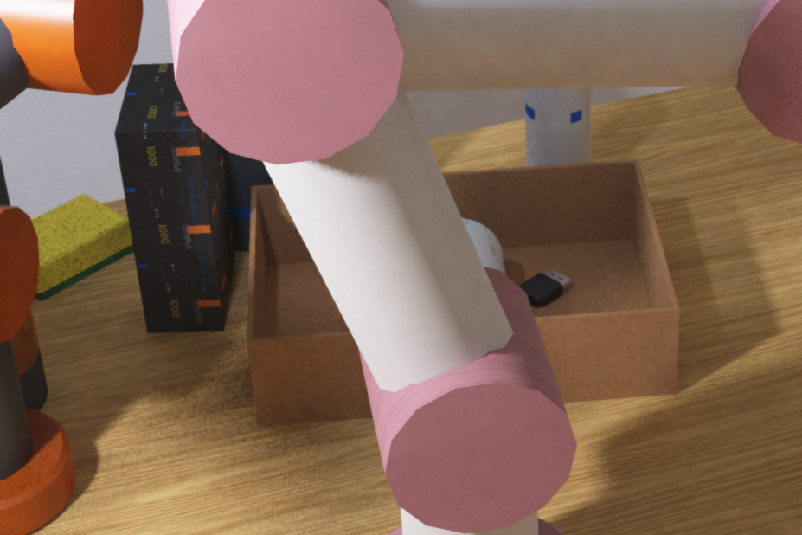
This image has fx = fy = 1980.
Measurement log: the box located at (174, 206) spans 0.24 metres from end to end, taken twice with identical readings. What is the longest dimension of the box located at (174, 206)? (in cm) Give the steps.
Actual span ≈ 24.0 cm (as stated)
No estimate is needed, so the answer is 24.0 cm.
